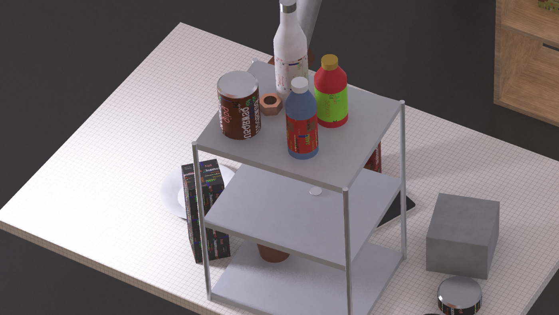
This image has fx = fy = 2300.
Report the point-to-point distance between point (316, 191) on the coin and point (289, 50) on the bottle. 1.1 feet.
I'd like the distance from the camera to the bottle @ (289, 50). 13.5 feet.
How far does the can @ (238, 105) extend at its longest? 0.4 feet.
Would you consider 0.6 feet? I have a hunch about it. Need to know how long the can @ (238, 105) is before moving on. 0.4 feet.
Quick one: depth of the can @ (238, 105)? 13.4 feet.
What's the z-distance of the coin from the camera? 14.2 feet.
